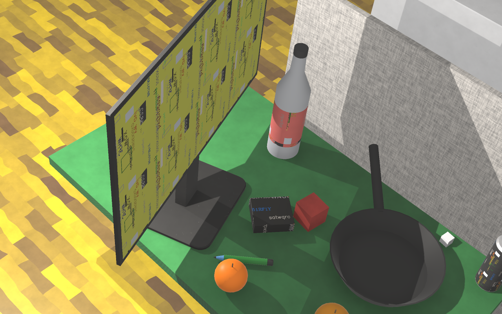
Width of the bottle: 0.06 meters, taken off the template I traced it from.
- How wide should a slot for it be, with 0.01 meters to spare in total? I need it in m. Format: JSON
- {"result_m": 0.07}
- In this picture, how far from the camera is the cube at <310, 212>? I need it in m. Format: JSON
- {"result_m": 1.23}
